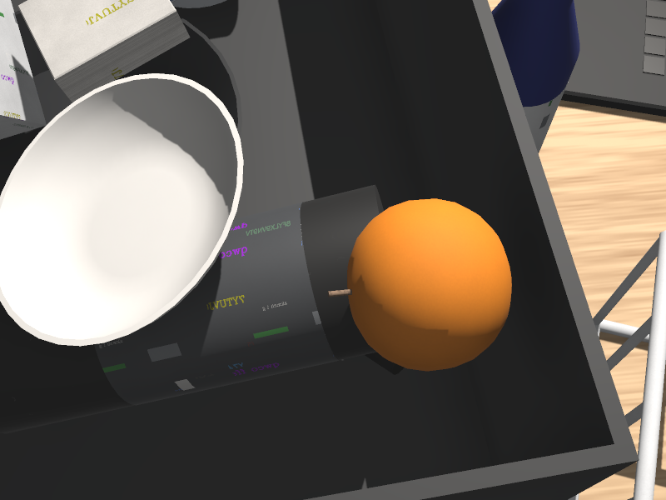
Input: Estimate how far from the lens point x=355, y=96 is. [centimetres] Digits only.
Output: 61.7
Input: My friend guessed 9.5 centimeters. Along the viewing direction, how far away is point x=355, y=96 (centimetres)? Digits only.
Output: 61.7
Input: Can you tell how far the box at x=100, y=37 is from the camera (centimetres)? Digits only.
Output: 49.8
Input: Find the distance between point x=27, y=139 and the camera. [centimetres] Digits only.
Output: 59.9
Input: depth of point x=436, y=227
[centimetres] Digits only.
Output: 31.9
